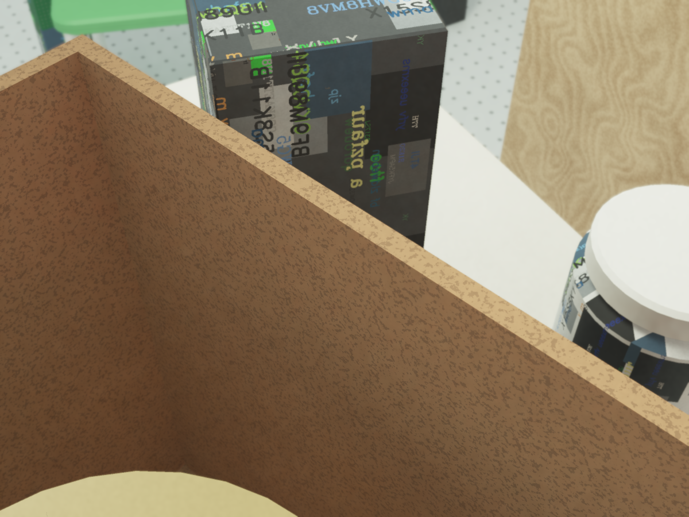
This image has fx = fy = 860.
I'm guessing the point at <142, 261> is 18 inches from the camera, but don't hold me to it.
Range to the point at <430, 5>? 10.3 inches.
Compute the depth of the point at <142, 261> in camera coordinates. 11 inches.
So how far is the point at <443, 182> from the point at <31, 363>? 11.8 inches.
